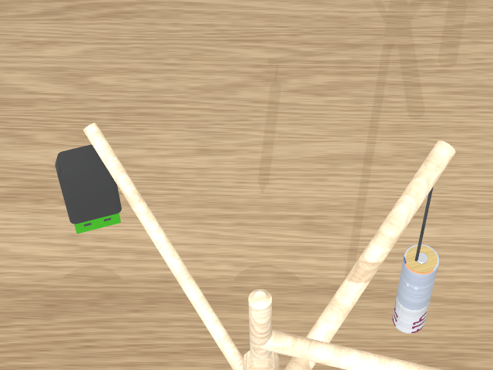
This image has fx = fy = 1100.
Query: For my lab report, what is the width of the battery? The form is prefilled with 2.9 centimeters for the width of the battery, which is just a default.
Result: 1.7 centimeters
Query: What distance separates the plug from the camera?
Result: 46.7 centimeters
